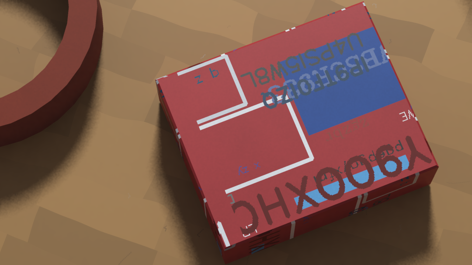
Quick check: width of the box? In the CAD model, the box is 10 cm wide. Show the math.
Physical span = 10.0 cm (as stated)
So the width is 10.0 cm.
